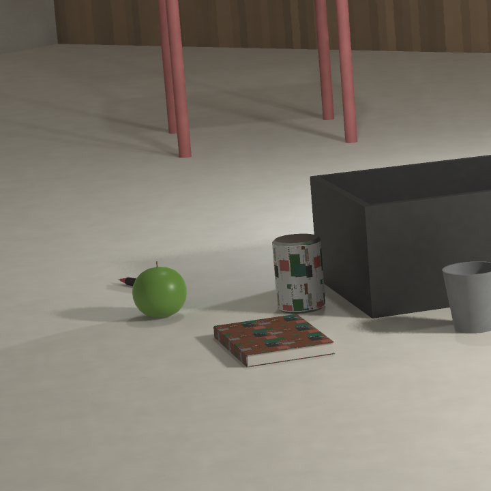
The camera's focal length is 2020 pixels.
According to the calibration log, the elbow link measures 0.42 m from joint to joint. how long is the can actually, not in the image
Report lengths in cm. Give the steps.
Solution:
Depth ≈ 306.0 cm
Edges: (295, 234), (301, 313)
Size in the image = sqrt((301 - 295)^2 + (313 - 234)^2) = 79 px
Physical size = depth * size in the image / focal length = 306.0 * 79 / 2020 = 12.0 cm
